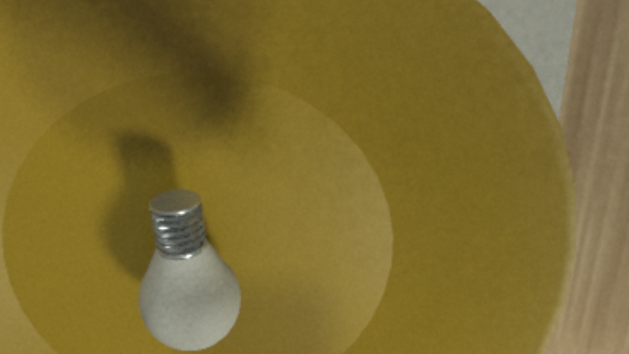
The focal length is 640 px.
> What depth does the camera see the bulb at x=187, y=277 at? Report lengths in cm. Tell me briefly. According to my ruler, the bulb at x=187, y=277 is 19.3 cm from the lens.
Based on your figure, 19.3 cm.
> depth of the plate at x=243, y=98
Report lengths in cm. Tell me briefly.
20 cm.
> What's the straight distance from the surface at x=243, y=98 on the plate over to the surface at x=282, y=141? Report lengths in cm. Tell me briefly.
Straight line: 1.9 cm.
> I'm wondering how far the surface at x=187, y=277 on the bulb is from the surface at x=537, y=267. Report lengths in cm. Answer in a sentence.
It comes to 11.3 cm.
